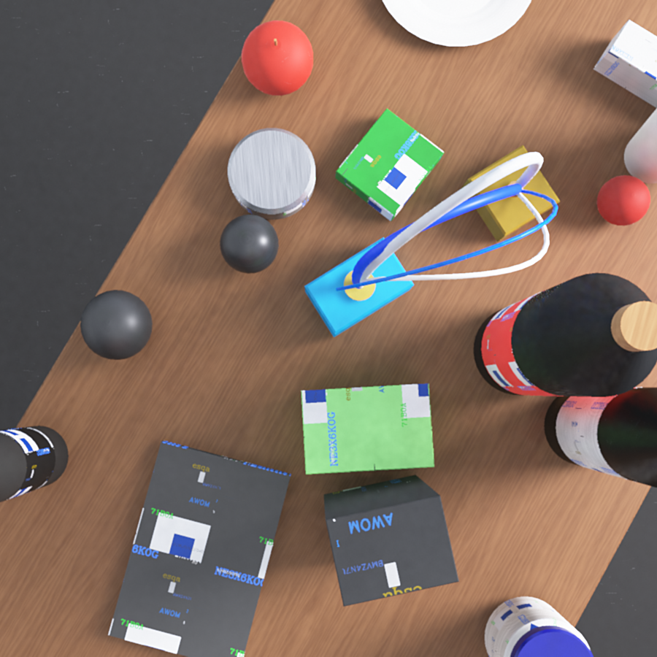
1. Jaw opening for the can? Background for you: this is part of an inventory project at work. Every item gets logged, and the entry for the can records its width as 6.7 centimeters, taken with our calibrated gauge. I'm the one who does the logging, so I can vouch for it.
6.7 centimeters
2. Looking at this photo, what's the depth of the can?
62.3 centimeters
